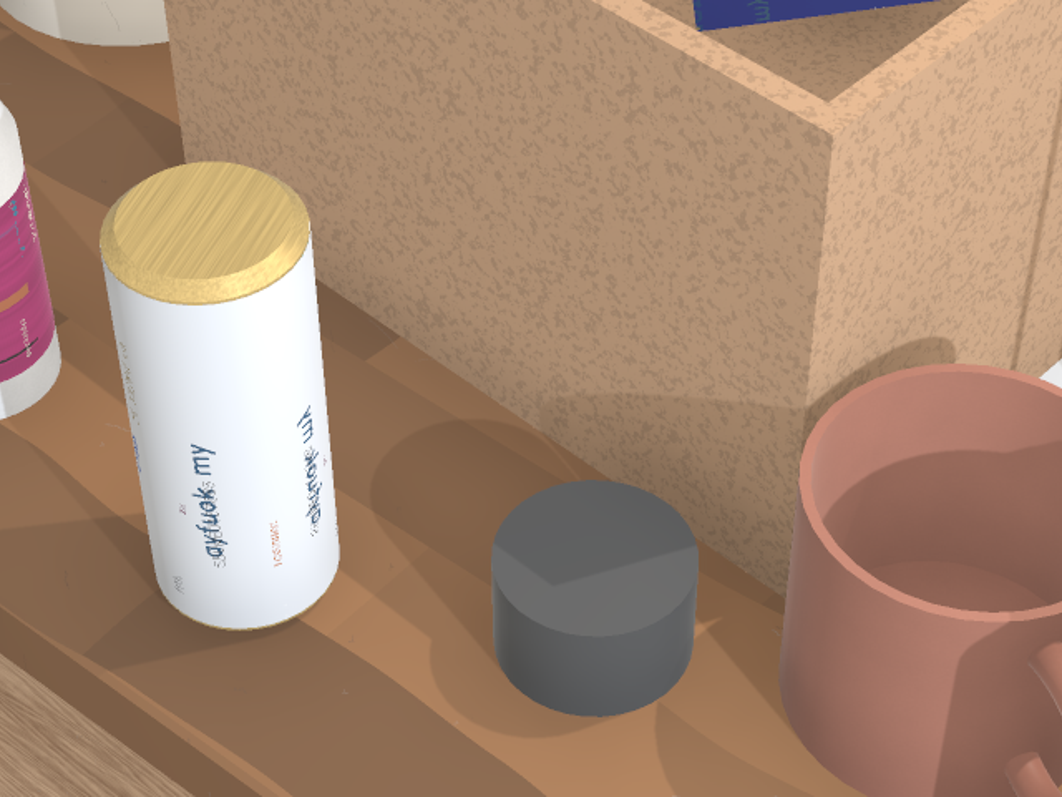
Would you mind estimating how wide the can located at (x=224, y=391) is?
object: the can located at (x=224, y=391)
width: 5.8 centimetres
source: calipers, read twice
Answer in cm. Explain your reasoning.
True span = 5.8 cm (given)
Answer: 5.8 cm
